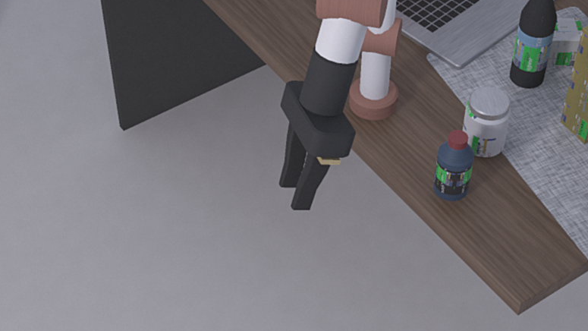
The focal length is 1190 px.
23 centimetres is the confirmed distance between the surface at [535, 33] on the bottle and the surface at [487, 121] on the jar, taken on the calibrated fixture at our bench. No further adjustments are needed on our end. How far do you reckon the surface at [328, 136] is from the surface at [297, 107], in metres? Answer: The straight-line distance between the surface at [328, 136] and the surface at [297, 107] is 0.07 m.
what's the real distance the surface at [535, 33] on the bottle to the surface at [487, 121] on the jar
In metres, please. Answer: The surface at [535, 33] on the bottle and the surface at [487, 121] on the jar are 0.23 m apart.
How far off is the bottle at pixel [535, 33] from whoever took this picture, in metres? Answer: In camera coordinates, the bottle at pixel [535, 33] has a depth of 2.35 m.
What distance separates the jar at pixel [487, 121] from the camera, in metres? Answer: The distance between the lens and the jar at pixel [487, 121] is 2.25 m.
